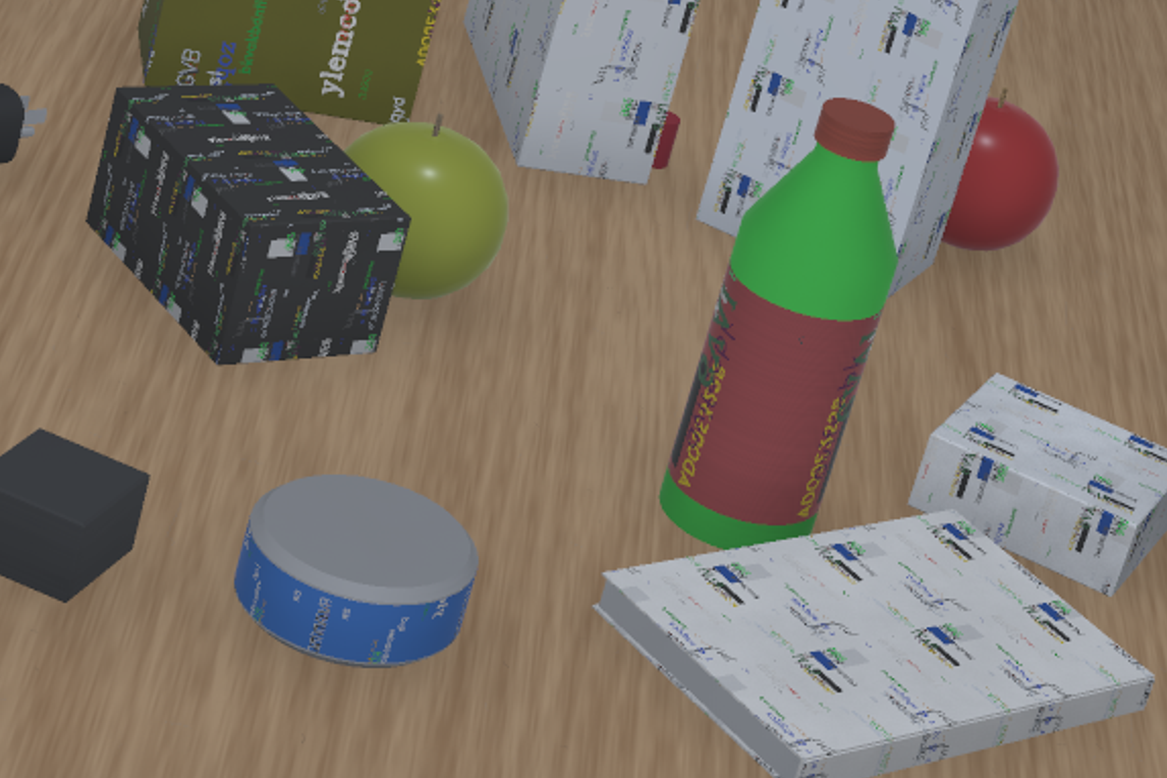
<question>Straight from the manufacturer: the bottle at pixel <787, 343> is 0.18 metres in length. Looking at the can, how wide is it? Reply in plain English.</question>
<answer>For the can, the width is 0.08 metres.</answer>
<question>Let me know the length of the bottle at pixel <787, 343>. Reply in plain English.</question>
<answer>The longest visible dimension of the bottle at pixel <787, 343> is 0.18 metres.</answer>
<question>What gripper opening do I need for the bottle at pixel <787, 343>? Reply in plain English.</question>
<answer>Edge to edge, the bottle at pixel <787, 343> spans 0.06 metres.</answer>
